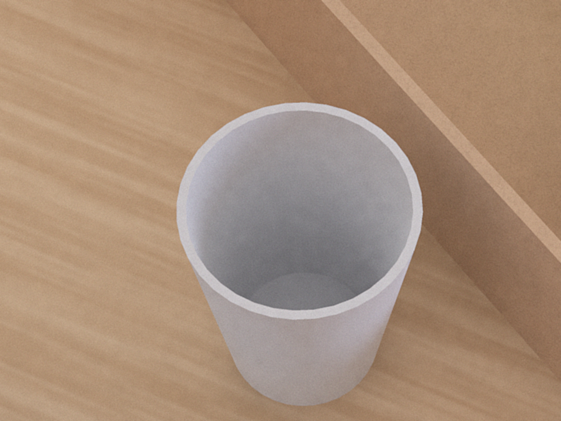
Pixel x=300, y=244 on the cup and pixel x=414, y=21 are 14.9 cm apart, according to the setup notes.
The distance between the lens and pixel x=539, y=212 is 79.7 cm.
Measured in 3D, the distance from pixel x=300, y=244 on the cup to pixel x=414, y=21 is 14.9 cm.
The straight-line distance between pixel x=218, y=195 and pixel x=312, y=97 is 14.3 cm.
